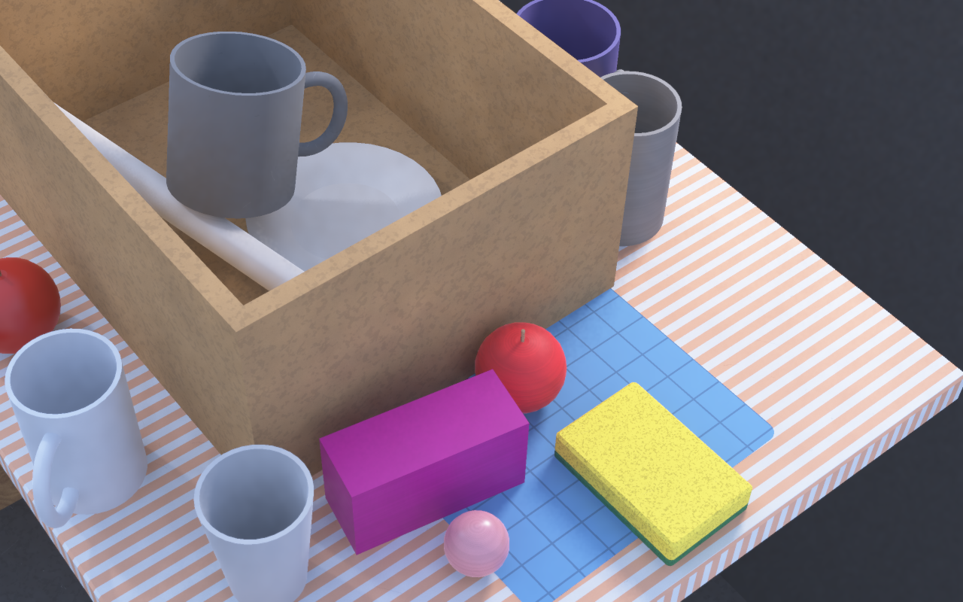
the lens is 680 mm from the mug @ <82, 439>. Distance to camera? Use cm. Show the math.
Depth = 68.0 cm, as given
No estimate is needed, so the answer is 68.0 cm.
